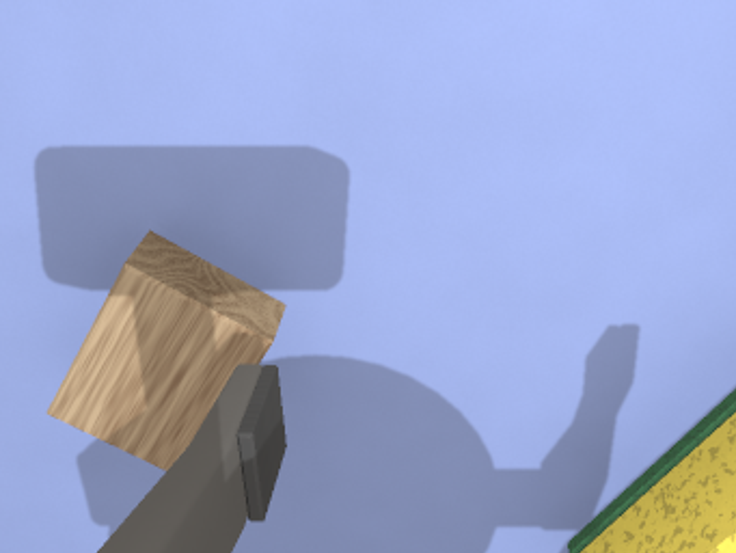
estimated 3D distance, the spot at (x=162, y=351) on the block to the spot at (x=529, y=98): 4 in
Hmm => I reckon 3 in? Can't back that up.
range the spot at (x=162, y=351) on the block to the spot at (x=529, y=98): 4 in
